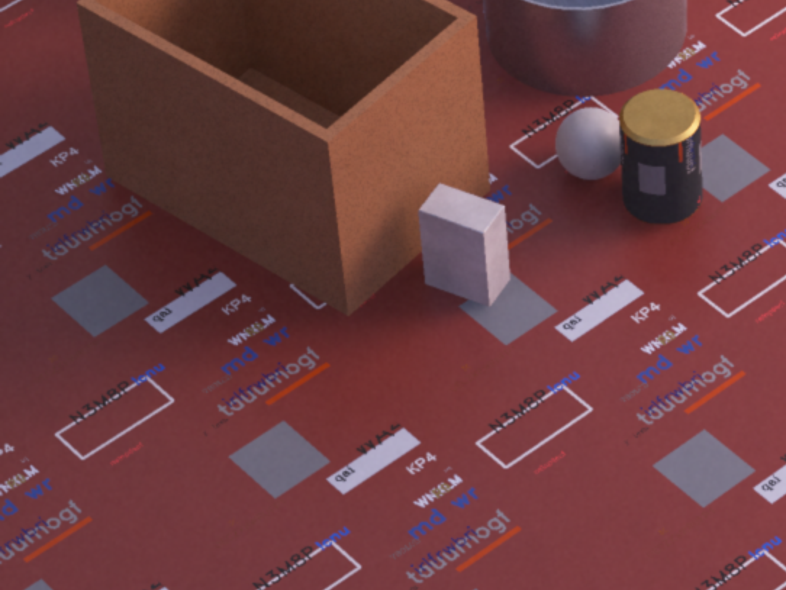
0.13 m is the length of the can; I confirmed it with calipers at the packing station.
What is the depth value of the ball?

3.95 m

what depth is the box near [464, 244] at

3.84 m

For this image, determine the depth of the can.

3.89 m

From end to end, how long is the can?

0.13 m

